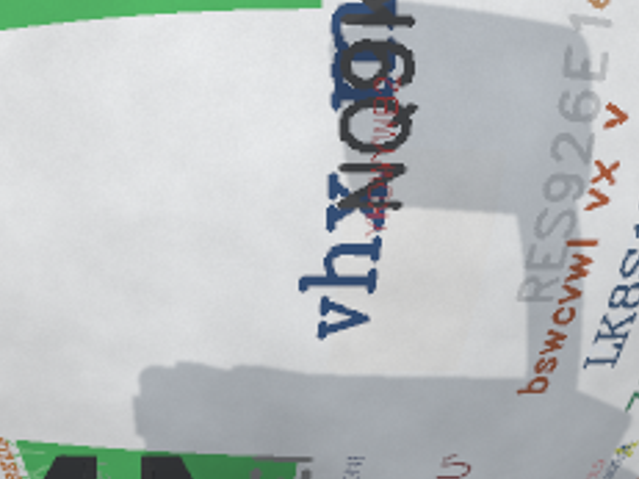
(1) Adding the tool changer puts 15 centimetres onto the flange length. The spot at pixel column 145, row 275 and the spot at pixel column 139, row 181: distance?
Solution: Approximately 3.1 centimetres.
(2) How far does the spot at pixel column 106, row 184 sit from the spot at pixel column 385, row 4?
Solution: Approximately 8.6 centimetres.
